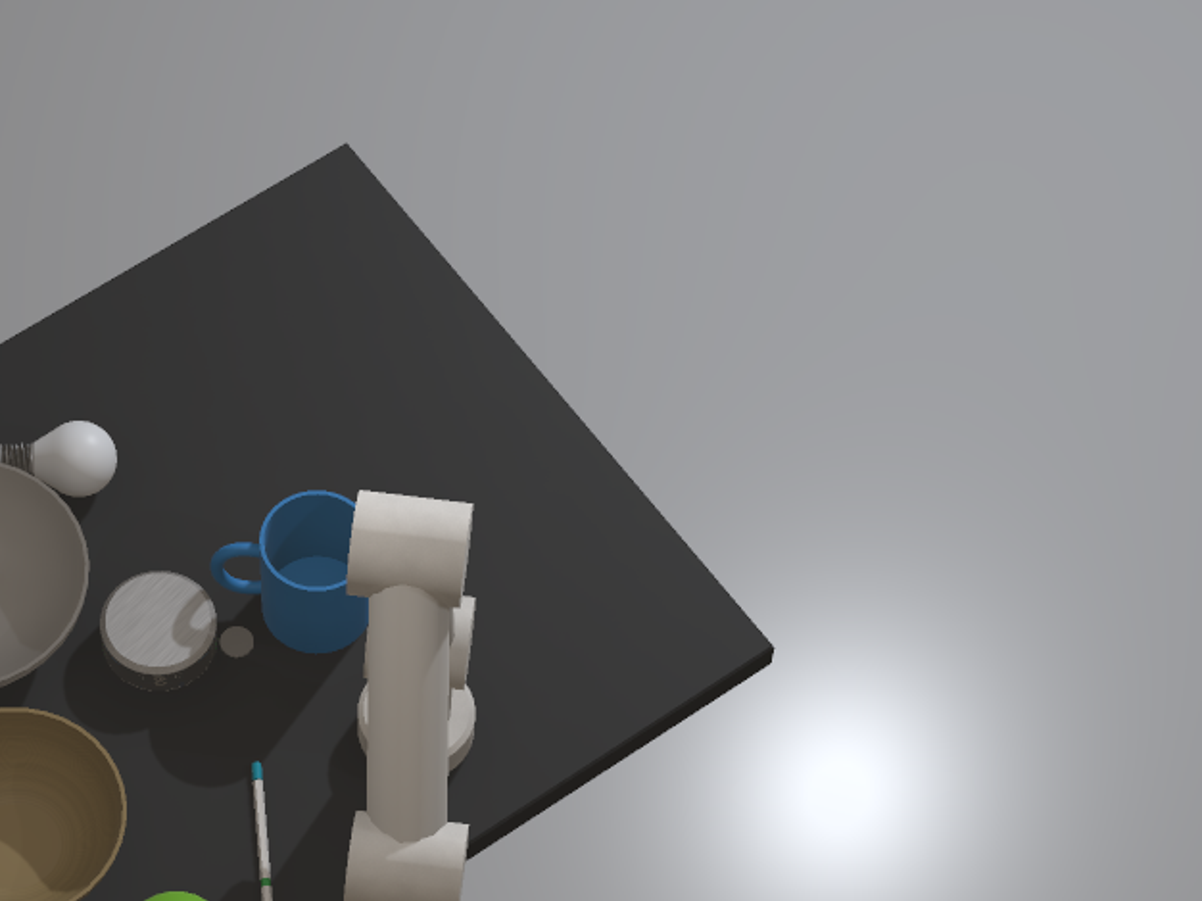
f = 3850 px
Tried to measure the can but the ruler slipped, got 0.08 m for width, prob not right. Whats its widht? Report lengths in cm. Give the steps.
Distance from the camera ≈ 279.6 cm
Opposite edges: (100, 631), (216, 631)
Size in pixels = 216 - 100 = 116 px
True size = distance from the camera * size in pixels / focal length = 279.6 * 116 / 3850 = 8.4 cm
